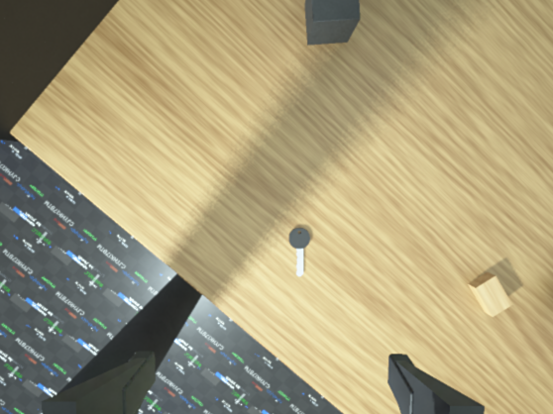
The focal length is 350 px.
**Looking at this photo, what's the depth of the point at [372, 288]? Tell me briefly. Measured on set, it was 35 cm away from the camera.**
The stated value is 35 cm.

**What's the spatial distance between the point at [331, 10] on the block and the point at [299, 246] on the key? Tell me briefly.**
Straight line: 20.4 cm.

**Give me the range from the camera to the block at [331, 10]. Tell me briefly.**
It's 27.9 cm away.

